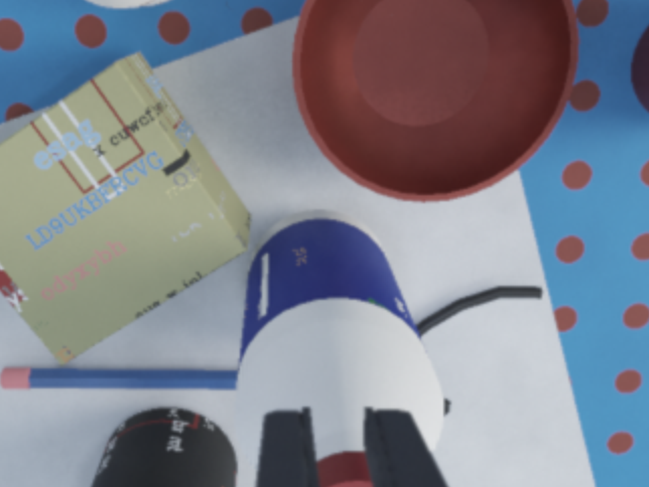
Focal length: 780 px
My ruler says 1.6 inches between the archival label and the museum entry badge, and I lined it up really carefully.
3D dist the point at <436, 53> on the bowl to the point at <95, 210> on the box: 5.9 inches
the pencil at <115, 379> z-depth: 14 inches
